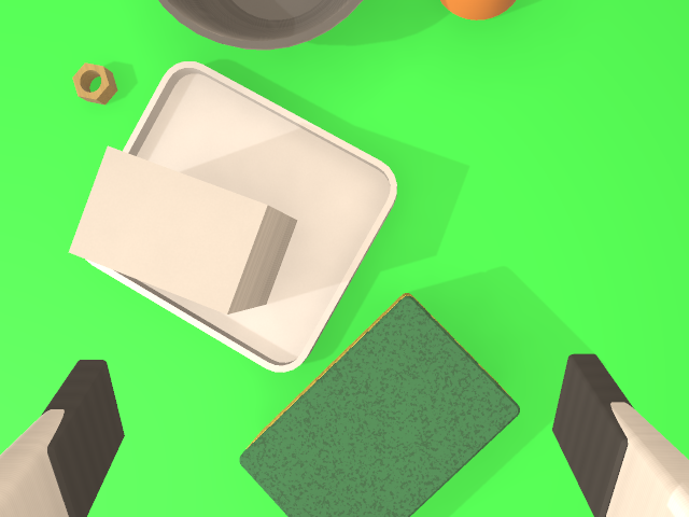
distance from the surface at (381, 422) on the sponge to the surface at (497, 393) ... 0.05 m
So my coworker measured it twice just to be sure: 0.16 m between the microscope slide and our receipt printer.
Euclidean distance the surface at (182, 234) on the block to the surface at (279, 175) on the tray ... 0.07 m
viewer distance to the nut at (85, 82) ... 0.26 m
